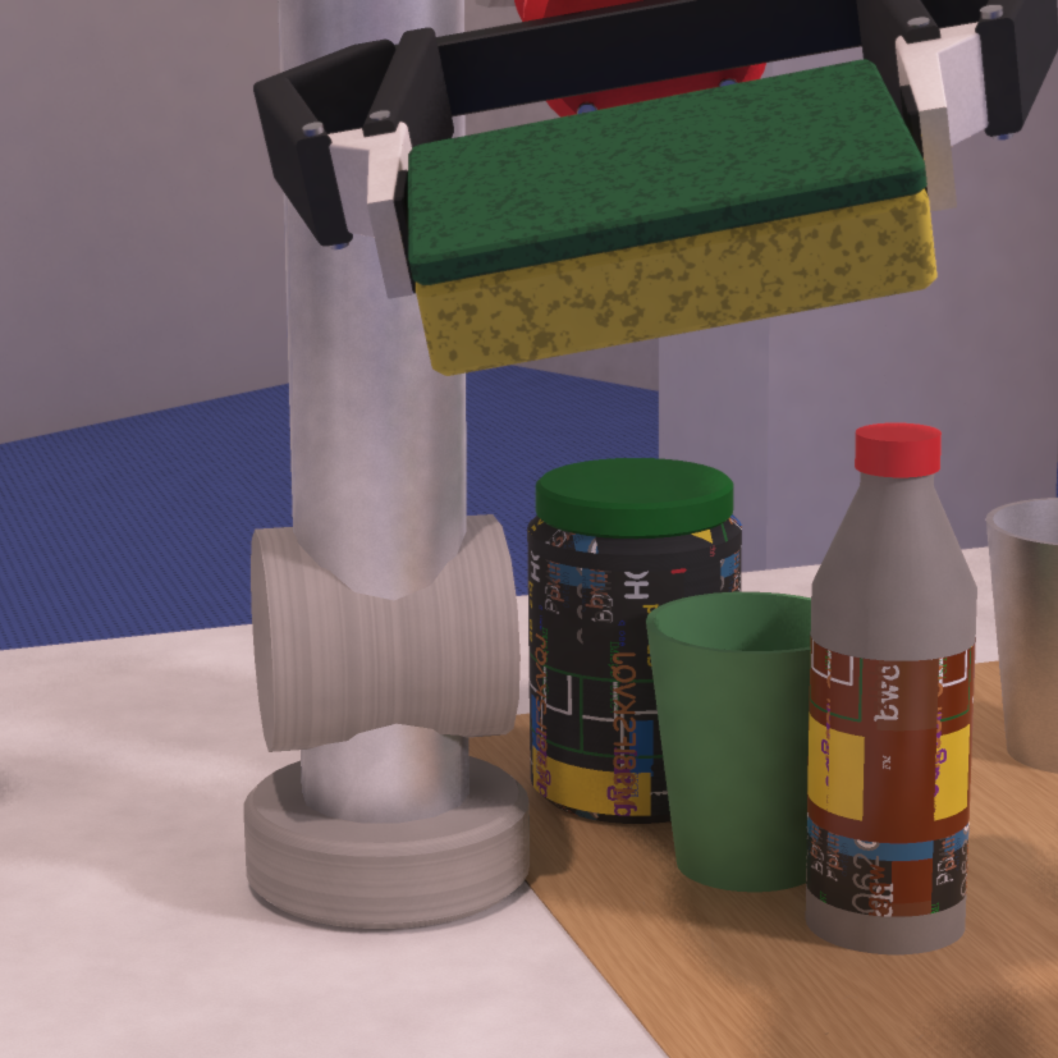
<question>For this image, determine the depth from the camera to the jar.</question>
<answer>It's about 1044 millimeters away.</answer>
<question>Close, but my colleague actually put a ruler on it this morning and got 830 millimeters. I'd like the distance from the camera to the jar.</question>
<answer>That's 830 millimeters.</answer>
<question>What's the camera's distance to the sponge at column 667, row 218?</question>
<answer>That's 383 millimeters.</answer>
